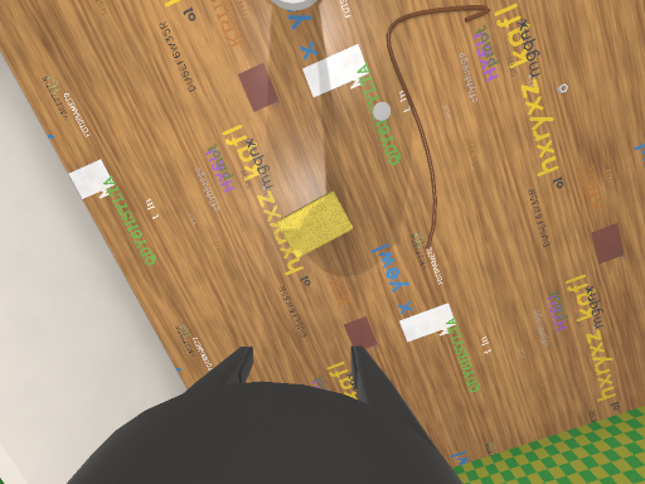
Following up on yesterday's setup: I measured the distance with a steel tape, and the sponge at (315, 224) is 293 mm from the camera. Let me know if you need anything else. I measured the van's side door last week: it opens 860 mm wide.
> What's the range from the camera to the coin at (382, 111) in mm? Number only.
299
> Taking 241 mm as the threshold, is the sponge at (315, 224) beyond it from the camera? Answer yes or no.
yes
